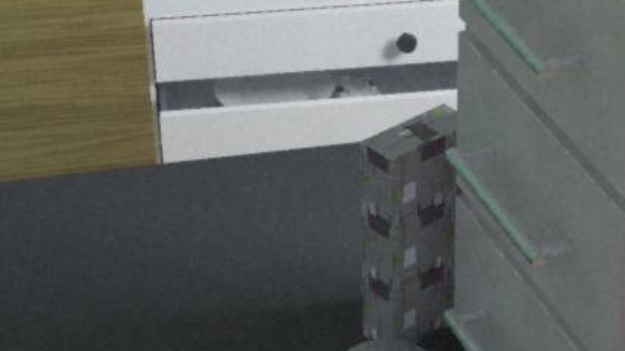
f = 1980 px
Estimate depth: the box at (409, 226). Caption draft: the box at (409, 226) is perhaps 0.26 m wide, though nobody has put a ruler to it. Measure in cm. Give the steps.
Real size ≈ 7.7 cm
Opposite edges: (361, 224), (454, 222)
Size in pixels = √((454 - 361)² + (224 - 222)²) = 93 px
Depth = focal length × real size / size in pixels = 1980 × 7.7 / 93 = 163.9 cm
